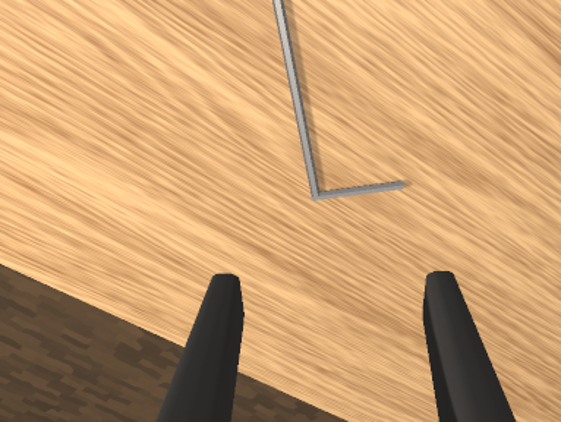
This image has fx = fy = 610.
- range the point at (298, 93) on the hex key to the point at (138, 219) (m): 0.074
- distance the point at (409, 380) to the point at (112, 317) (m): 1.487
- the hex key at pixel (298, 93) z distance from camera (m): 0.178
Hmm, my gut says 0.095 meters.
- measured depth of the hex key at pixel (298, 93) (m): 0.178
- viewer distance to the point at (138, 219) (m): 0.213
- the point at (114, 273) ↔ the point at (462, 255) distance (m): 0.126
